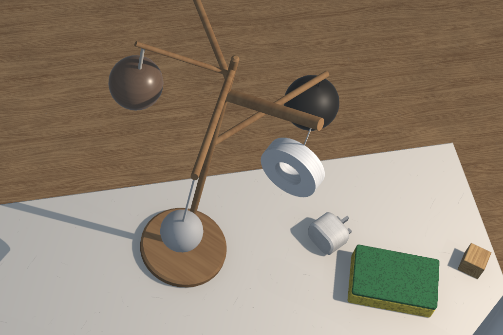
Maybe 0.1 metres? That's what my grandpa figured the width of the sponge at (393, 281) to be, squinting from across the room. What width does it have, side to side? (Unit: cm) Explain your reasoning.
Depth ≈ 167.6 cm
Edges: (388, 310), (399, 252)
Size in the image = √((399 - 388)² + (310 - 252)²) = 59 px
Focal length ≈ 1310 px
Actual size = depth · size in the image / focal length = 167.6 · 59 / 1310 = 7.5 cm
